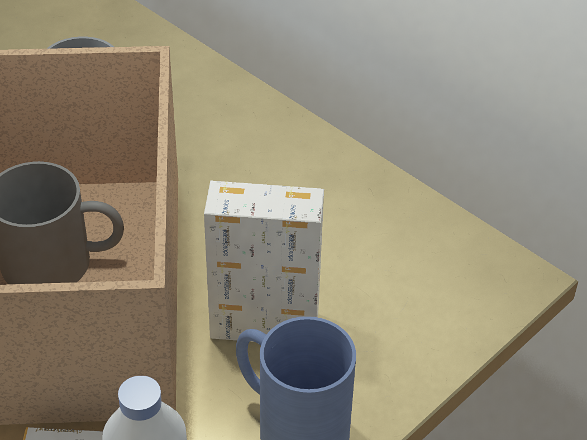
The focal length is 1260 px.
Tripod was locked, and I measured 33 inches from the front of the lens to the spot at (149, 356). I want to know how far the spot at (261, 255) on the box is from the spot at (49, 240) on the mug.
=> 6.6 inches.
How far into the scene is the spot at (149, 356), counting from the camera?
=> 33 inches.
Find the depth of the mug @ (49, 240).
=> 36.5 inches.
